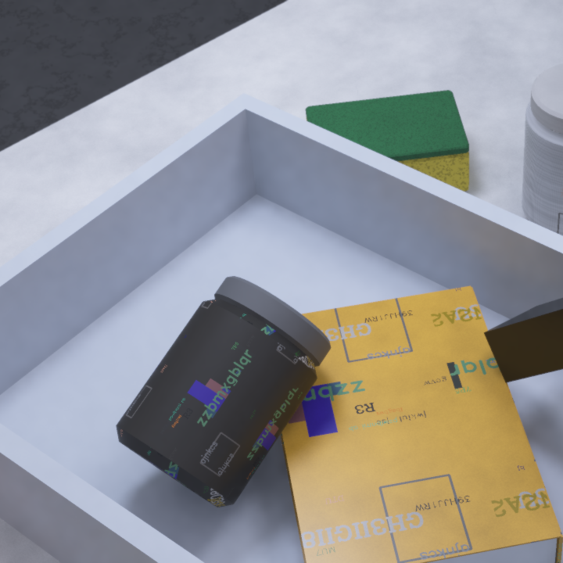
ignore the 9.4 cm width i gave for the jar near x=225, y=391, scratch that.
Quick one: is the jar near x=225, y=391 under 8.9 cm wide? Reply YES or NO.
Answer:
YES
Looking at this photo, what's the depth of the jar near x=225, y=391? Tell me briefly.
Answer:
Approximately 68 cm.
